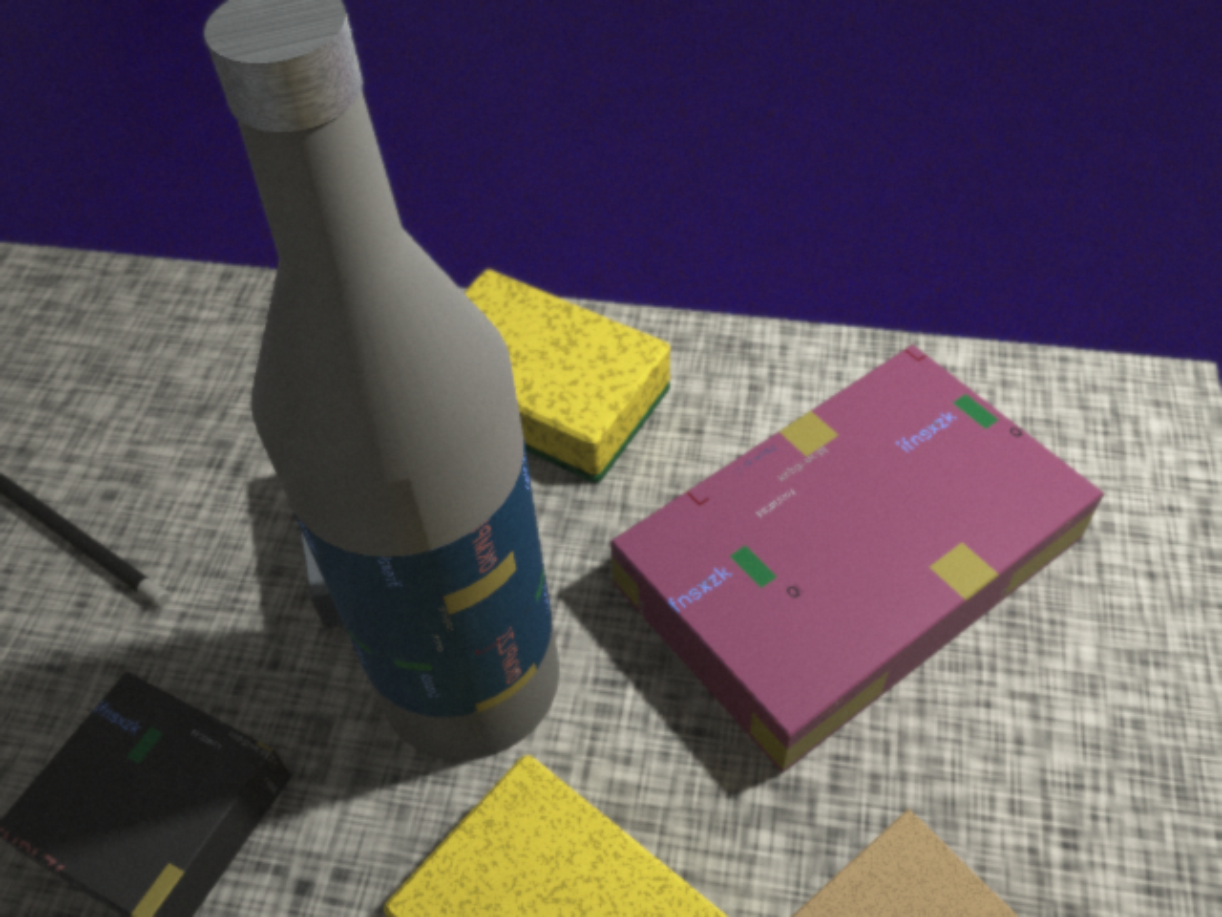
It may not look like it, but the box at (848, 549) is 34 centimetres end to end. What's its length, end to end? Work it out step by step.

True span = 34.0 cm (given)
No estimate is needed, so the answer is 34.0 cm.
